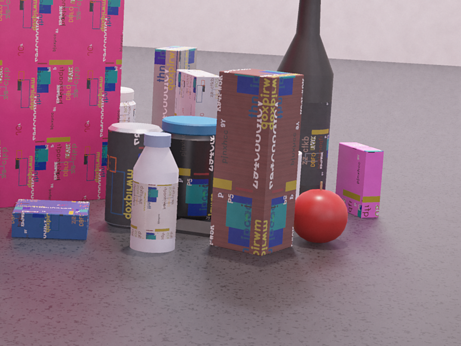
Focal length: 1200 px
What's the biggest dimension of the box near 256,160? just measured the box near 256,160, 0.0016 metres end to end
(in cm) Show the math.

0.0016 metres can't be right, so I'll go by the picture.
Distance ≈ 135.8 cm
Edges: (249, 253), (261, 70)
Apparent span = sqrt((261 - 249)^2 + (253 - 70)^2) = 183 px
Actual span = distance * apparent span / focal length = 135.8 * 183 / 1200 = 20.7 cm
